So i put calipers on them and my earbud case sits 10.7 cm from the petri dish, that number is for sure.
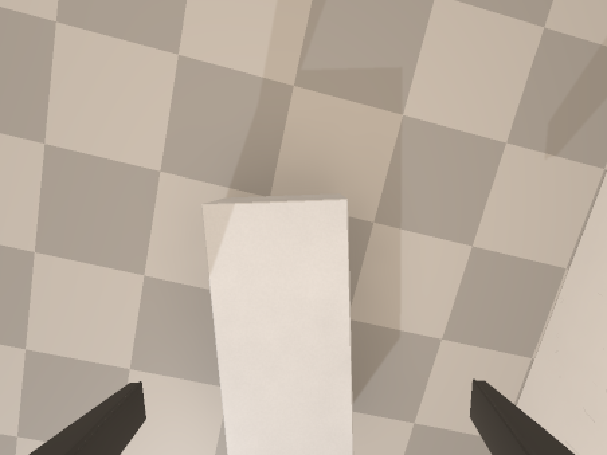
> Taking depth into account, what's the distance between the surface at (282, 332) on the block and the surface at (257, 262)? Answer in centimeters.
Just about 2.8 cm.
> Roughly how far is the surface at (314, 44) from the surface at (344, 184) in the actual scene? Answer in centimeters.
Close to 5.7 cm.
